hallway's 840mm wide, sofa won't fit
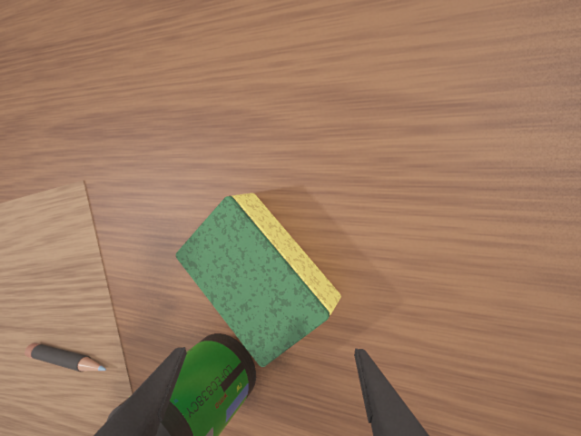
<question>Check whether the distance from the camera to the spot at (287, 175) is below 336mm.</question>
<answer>Yep.</answer>
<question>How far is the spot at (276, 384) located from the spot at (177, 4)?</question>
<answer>~349mm.</answer>
